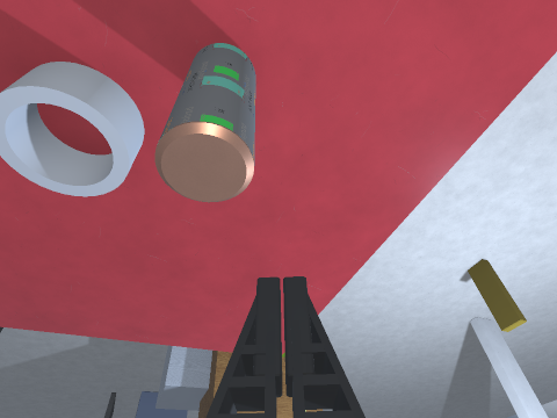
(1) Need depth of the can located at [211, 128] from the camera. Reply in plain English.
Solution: Somewhere near 159 millimetres.
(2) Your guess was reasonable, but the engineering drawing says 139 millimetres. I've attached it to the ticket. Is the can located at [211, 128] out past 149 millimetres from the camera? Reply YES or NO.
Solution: NO
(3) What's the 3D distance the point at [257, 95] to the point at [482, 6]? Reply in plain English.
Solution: 163 millimetres
